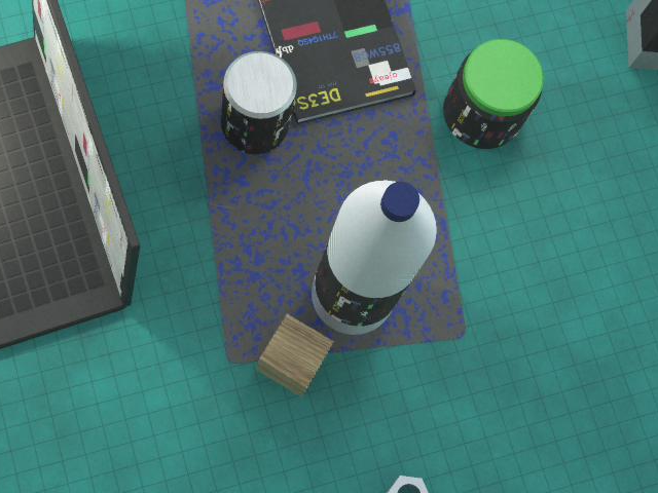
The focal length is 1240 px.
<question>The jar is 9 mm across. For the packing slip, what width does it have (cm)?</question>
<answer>I think there's been a mix-up: it looks like 9 cm, not 9 mm.</answer>
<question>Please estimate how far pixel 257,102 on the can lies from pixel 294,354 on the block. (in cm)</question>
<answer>26 cm.</answer>
